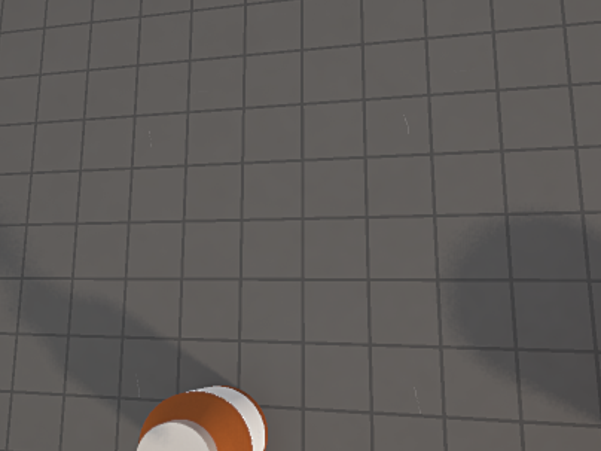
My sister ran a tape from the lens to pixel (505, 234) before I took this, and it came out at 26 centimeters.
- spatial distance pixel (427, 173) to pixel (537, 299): 7 centimeters
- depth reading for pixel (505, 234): 26 centimeters
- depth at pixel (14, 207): 27 centimeters
